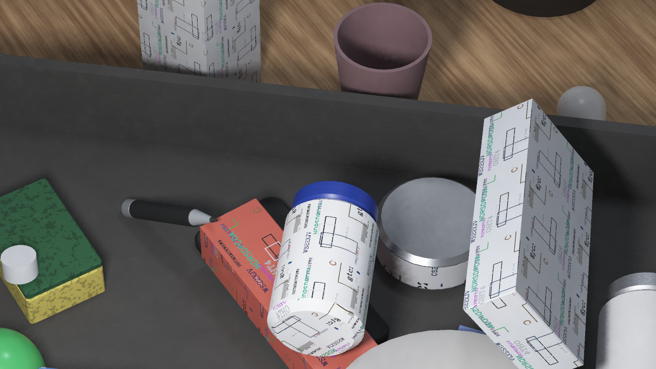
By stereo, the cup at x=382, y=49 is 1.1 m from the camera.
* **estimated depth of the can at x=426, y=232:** 1 m
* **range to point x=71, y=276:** 1 m
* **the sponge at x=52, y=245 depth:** 1 m
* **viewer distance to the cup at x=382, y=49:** 1.1 m
